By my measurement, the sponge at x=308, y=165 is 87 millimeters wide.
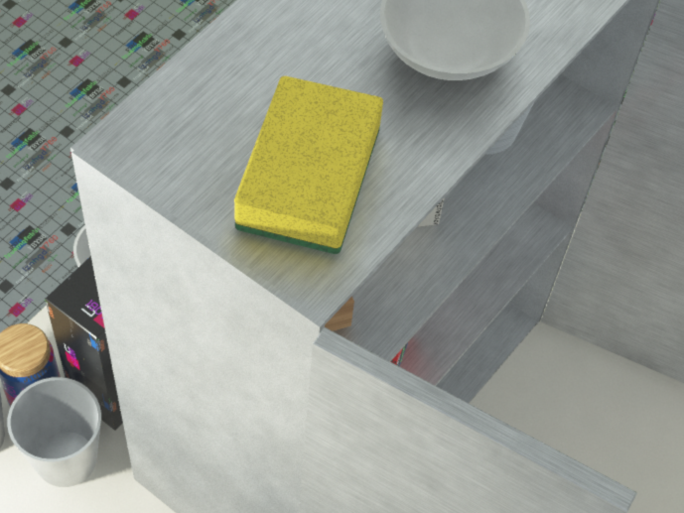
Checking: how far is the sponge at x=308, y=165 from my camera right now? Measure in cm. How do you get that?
Physical span = 8.7 cm (your figure)
Edge pixels: (254, 146), (363, 181)
Apparent span = √((363 − 254)² + (181 − 146)²) = 114 px
Focal length ≈ 1320 px
Distance from the camera = focal length × physical span / apparent span = 1320 × 8.7 / 114 = 100.7 cm
